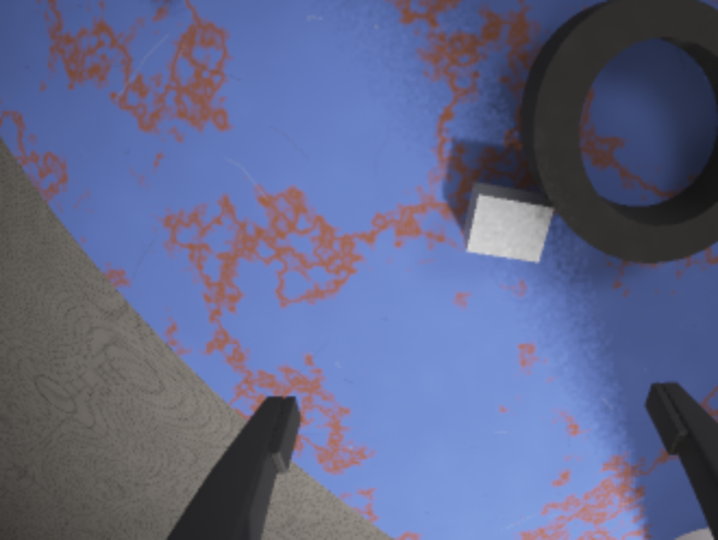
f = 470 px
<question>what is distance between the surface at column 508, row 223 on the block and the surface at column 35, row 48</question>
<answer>About 23.7 centimeters.</answer>
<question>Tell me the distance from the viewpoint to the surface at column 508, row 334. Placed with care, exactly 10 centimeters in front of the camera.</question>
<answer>10 centimeters.</answer>
